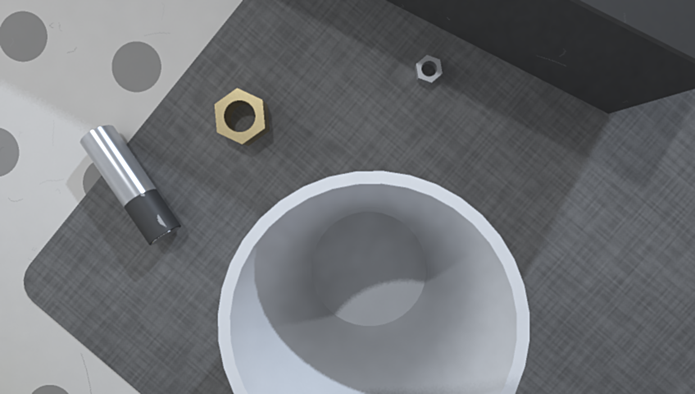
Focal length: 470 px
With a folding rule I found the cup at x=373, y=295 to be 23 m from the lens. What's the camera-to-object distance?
23 m can't be right. It looks like about 0.192 m.
